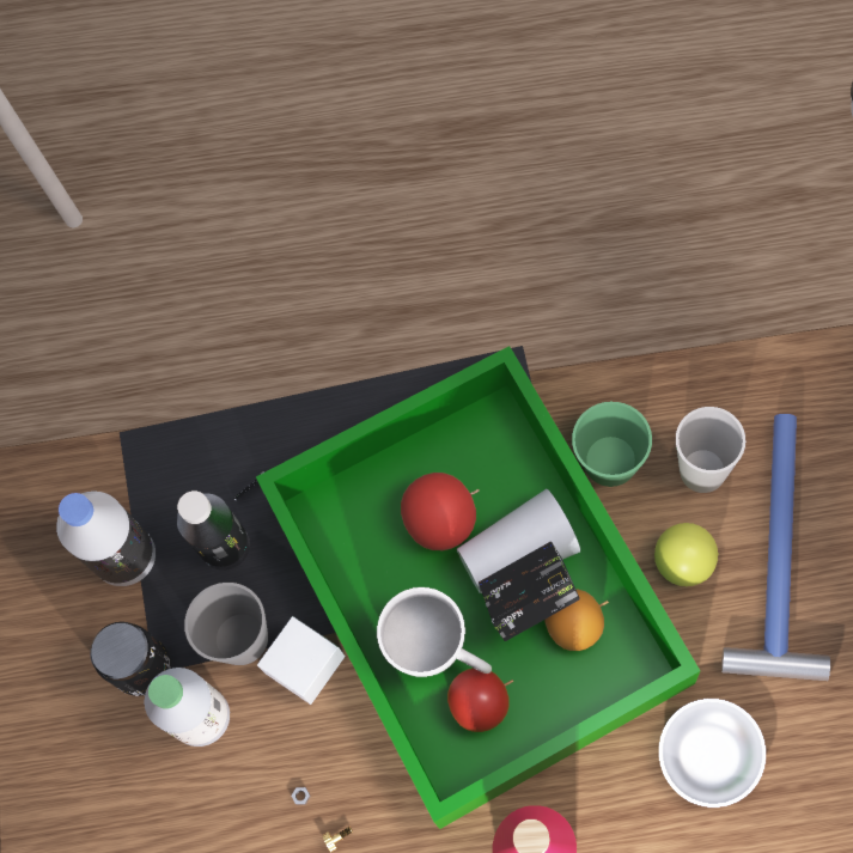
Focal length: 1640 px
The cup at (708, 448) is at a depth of 178 cm.
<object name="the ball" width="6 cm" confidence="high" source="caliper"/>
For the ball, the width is 6 cm.
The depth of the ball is 157 cm.
